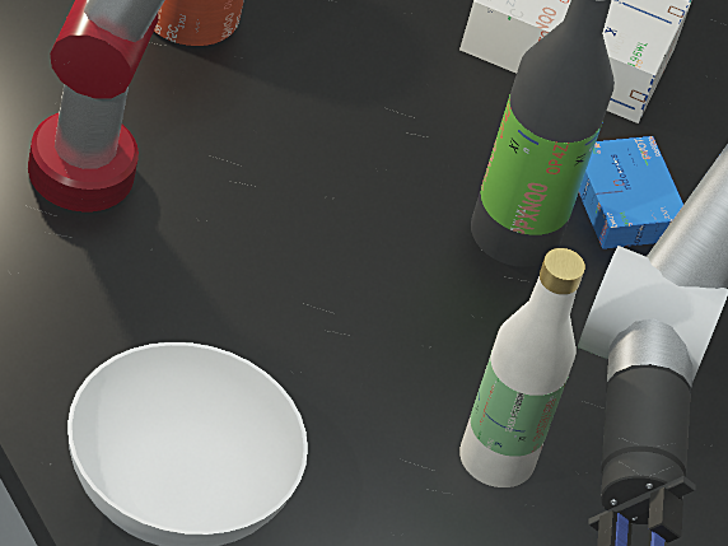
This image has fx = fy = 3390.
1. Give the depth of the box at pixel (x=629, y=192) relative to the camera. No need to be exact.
2.8 metres
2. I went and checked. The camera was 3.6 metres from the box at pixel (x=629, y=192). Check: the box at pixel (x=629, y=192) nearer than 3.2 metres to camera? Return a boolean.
false
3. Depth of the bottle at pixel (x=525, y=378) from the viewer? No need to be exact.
3.2 metres
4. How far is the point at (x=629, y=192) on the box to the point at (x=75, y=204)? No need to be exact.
0.6 metres
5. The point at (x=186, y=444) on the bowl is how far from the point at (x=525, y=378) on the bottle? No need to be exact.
0.3 metres
